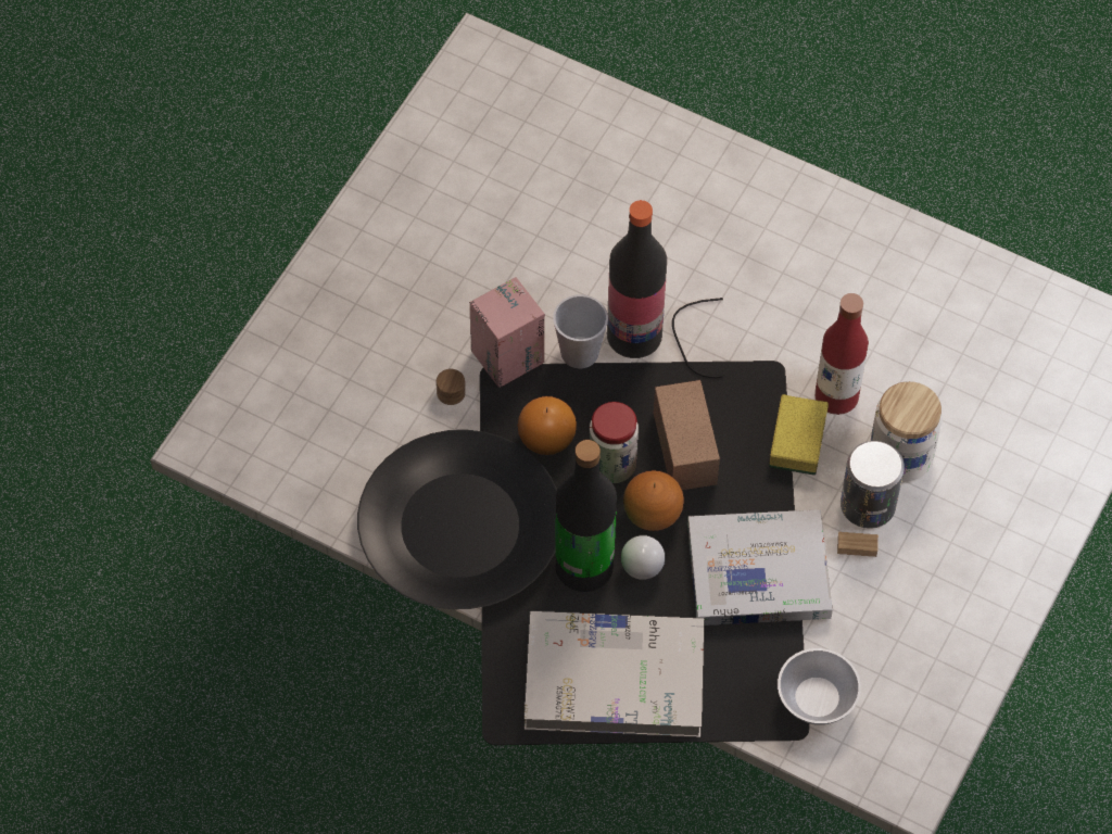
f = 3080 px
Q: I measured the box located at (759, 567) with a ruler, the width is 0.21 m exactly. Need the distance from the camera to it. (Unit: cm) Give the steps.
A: Actual size ≈ 21.0 cm (your figure)
Edges: (692, 571), (826, 564)
Apparent size = √((826 - 692)² + (571 - 564)²) = 134 px
Depth = focal length · actual size / apparent size = 3080 · 21.0 / 134 = 482.7 cm
